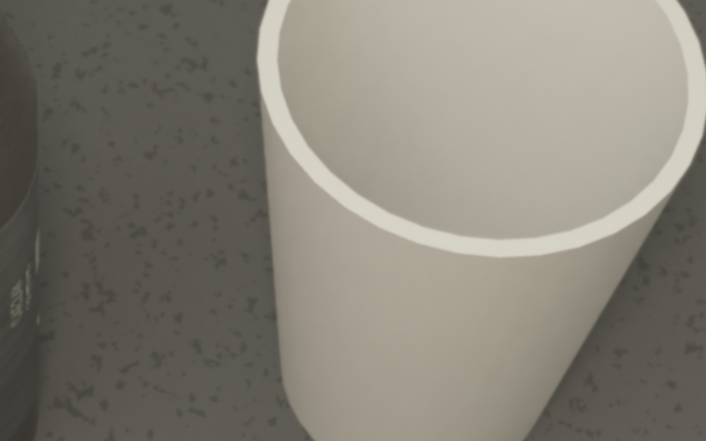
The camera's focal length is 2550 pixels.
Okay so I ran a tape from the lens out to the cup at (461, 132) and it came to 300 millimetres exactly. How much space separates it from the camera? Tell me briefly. The distance from the camera to the cup at (461, 132) is 300 millimetres.
